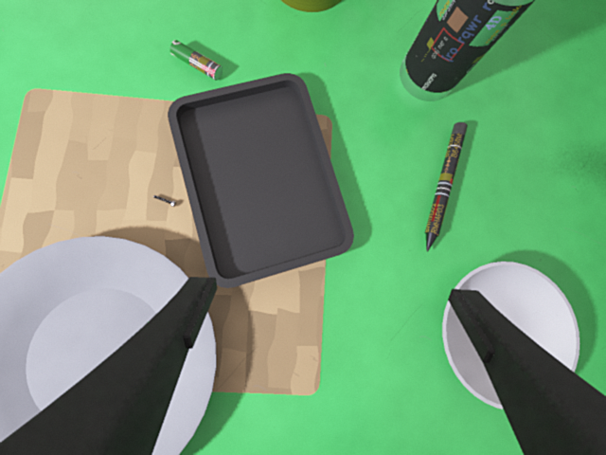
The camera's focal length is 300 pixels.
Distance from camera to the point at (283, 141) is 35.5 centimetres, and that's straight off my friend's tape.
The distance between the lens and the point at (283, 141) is 35.5 centimetres.
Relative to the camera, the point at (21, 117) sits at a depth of 34.2 centimetres.
